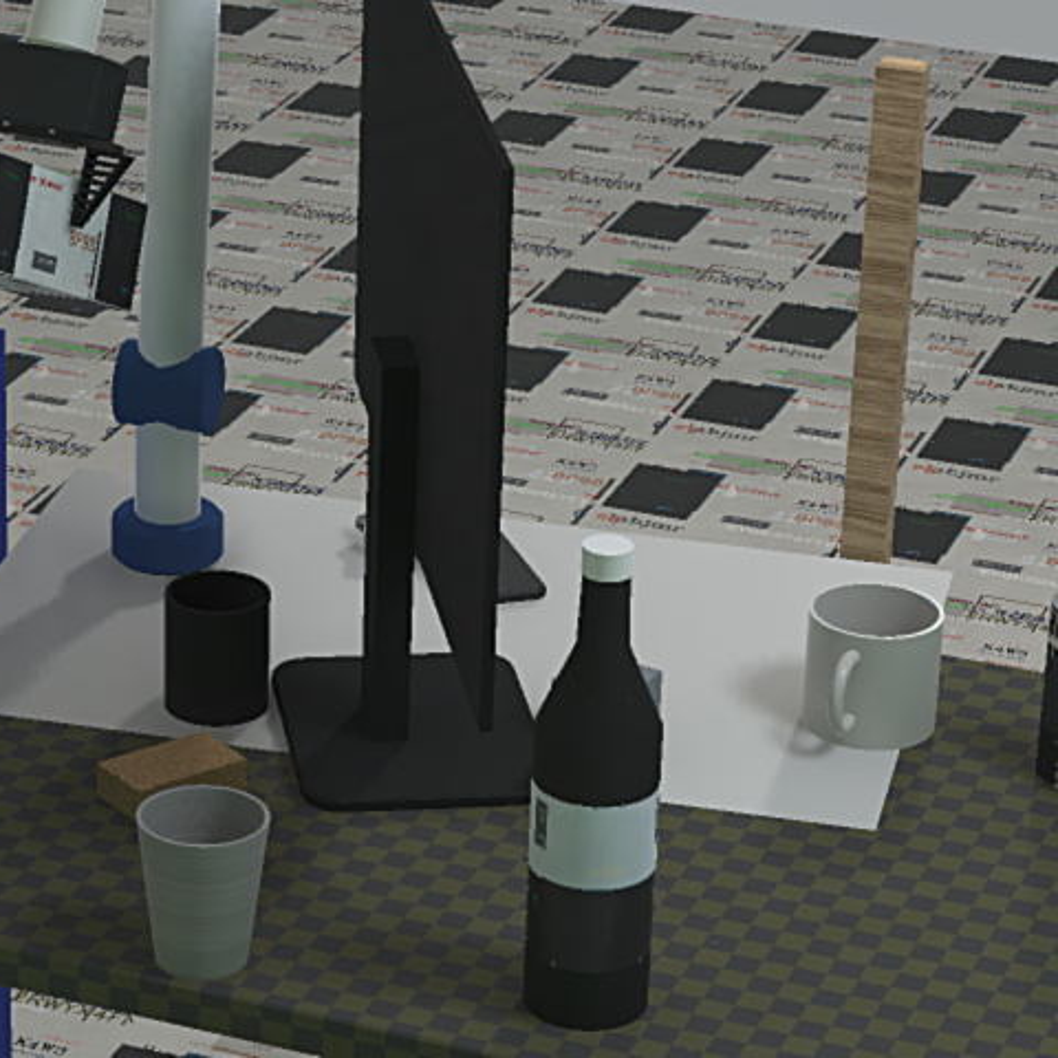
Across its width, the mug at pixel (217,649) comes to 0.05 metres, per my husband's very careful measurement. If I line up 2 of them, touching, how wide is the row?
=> Going by the figure you gave, it's 0.1 metres.
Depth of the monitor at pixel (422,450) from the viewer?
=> Depth: 2.1 metres.
